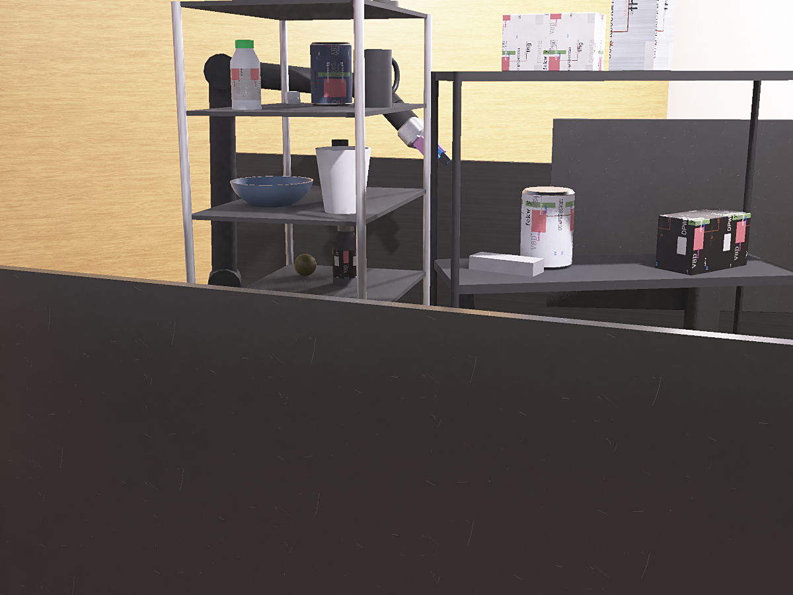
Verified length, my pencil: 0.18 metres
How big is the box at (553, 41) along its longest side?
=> about 0.13 metres
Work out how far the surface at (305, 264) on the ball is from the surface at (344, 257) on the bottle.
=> about 0.12 metres
